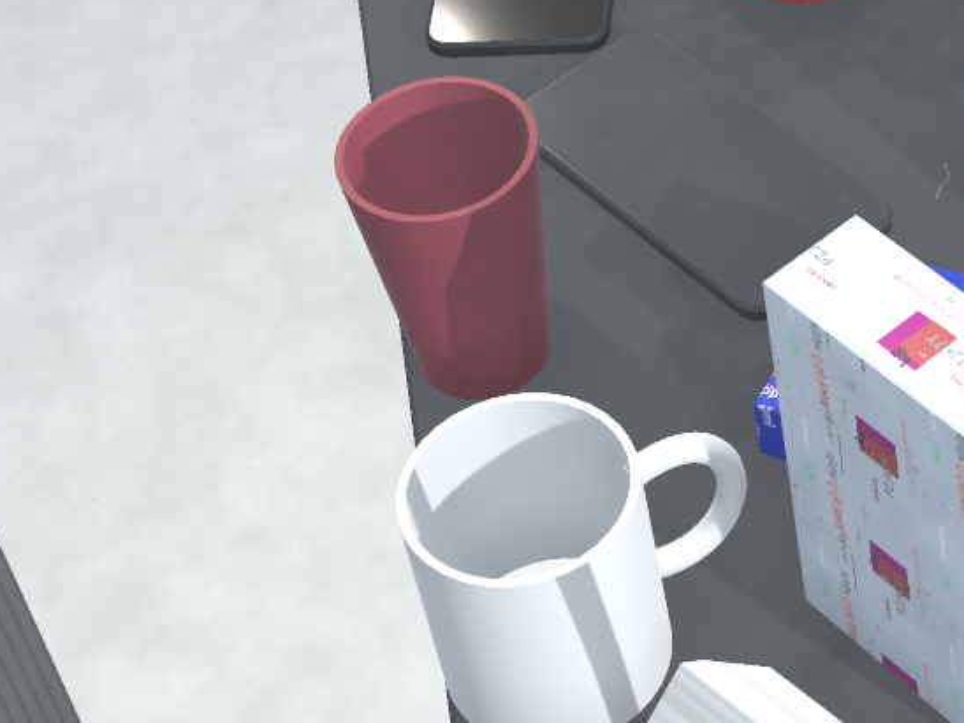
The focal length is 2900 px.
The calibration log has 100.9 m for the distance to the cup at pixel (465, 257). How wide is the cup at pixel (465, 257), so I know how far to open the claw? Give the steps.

100.9 m can't be right, so I'll go by the picture.
Depth ≈ 100.9 cm
Endpoints: (378, 272), (541, 201)
Size in pixels = √((541 - 378)² + (272 - 201)²) = 178 px
Actual size = depth × size in pixels / focal length = 100.9 × 178 / 2900 = 6.2 cm
